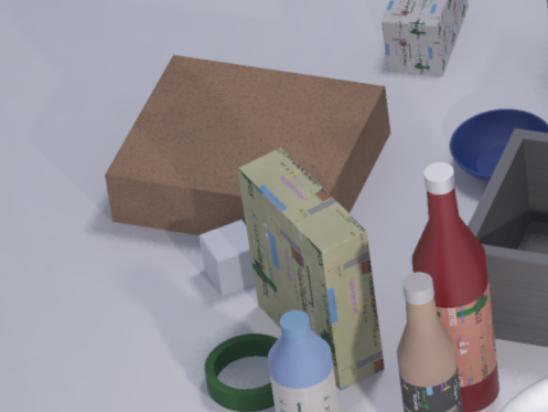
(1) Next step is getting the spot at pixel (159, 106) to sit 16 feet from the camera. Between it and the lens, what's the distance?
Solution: 17.7 feet
